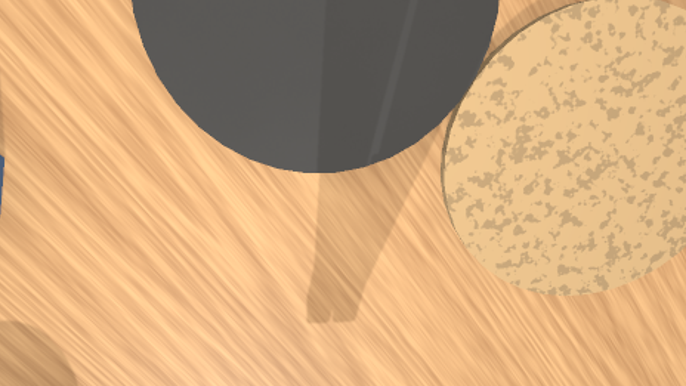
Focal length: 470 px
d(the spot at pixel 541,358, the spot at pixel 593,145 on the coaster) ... 7.7 cm
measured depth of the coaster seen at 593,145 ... 13.7 cm
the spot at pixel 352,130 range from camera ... 13 cm
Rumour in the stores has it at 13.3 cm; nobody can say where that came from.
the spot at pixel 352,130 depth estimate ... 13 cm
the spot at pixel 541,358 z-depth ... 16.5 cm
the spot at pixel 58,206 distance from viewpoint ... 13.5 cm
